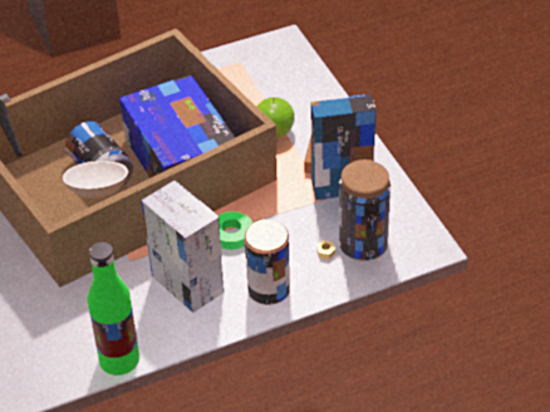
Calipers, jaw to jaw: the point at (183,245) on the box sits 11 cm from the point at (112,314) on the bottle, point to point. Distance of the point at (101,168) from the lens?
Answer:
approximately 161 cm
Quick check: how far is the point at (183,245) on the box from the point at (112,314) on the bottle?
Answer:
11 cm
